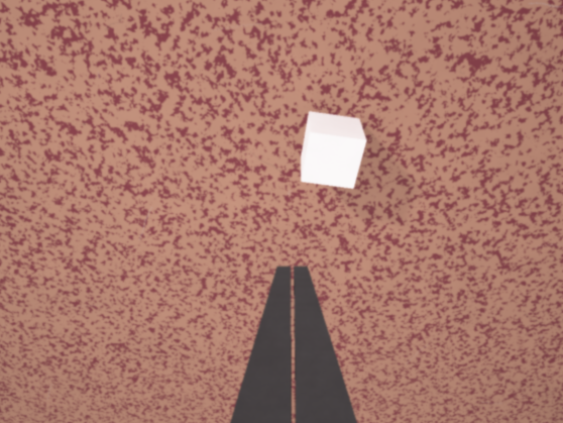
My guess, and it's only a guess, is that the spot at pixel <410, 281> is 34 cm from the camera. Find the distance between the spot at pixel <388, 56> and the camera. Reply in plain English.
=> It's roughly 18.3 cm from the lens.
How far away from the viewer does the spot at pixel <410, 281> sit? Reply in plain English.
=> 26.5 cm from the camera.
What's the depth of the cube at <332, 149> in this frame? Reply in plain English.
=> It's about 18.4 cm away.
